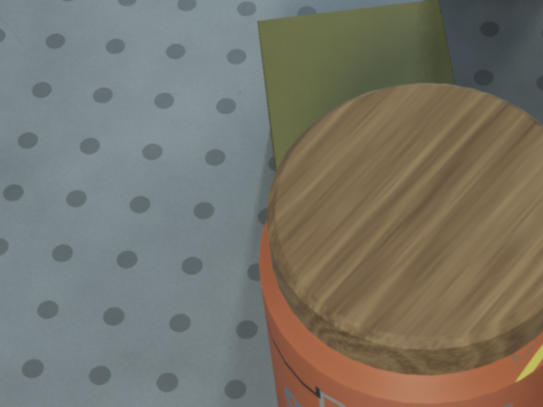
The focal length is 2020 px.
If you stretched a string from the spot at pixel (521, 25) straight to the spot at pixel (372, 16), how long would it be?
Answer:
About 8cm.
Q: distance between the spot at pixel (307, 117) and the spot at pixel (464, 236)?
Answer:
About 13cm.
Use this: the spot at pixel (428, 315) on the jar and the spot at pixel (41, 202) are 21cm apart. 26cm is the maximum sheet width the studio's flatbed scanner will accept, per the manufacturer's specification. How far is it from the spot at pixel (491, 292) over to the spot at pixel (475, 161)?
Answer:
About 3cm.
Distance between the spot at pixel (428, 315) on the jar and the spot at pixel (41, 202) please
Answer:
21cm.
